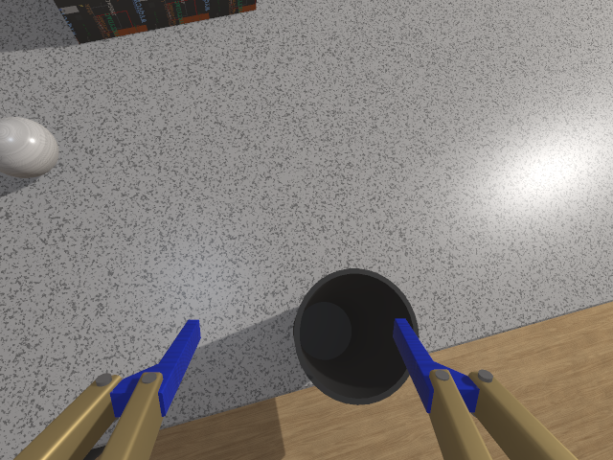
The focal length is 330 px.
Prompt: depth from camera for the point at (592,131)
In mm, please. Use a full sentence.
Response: The camera is separated from the point at (592,131) by 366 mm.

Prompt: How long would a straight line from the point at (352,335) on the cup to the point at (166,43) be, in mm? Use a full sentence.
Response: The direct distance between the point at (352,335) on the cup and the point at (166,43) works out to 309 mm.

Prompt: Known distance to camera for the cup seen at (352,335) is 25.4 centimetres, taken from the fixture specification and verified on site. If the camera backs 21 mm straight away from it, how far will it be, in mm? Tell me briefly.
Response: That would be 275 mm.

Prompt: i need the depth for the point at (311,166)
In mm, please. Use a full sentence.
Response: The point at (311,166) has a depth from the camera of 296 mm.

